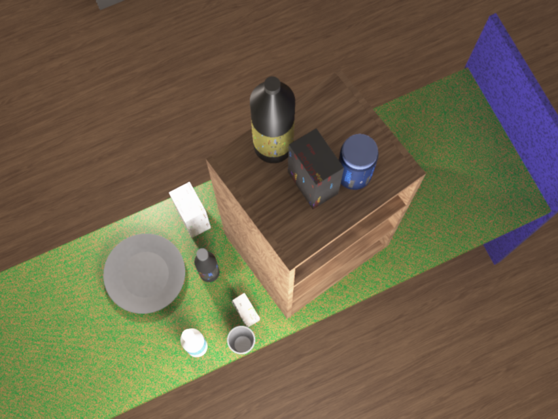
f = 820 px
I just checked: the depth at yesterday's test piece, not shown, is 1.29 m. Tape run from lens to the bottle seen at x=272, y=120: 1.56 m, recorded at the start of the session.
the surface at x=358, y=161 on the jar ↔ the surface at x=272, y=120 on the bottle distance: 0.2 m.
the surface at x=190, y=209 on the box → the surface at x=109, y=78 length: 1.27 m.
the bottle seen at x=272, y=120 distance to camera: 1.56 m.
